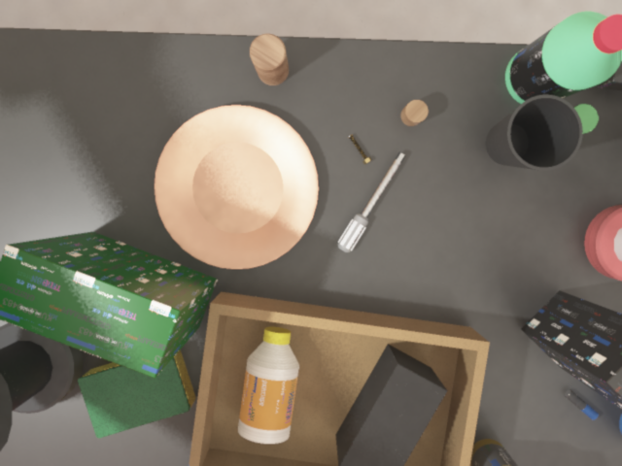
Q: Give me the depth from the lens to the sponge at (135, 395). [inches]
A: 26.5 in from the camera.
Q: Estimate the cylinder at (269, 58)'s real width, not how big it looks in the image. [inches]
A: 1.4 in or so.
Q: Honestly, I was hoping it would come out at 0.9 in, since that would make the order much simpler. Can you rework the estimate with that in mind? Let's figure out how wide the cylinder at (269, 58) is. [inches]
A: Close to 1.4 in.
